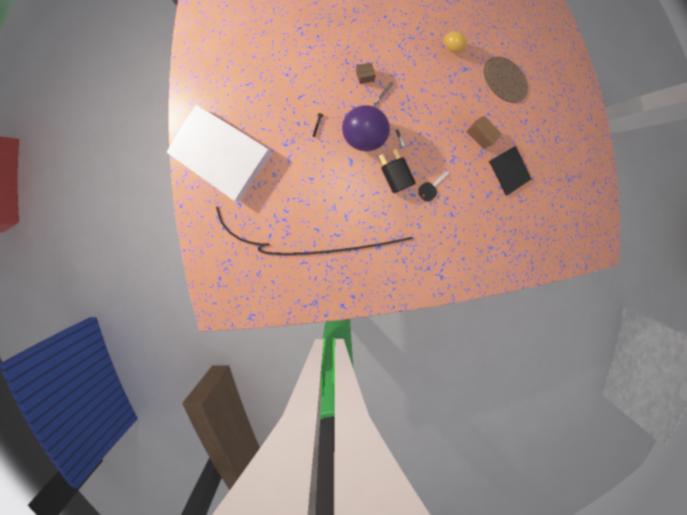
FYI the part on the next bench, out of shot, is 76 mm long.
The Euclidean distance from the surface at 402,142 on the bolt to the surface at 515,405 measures 1786 mm.
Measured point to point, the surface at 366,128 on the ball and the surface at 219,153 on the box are 217 mm apart.
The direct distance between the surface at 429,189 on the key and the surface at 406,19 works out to 312 mm.
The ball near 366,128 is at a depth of 331 mm.
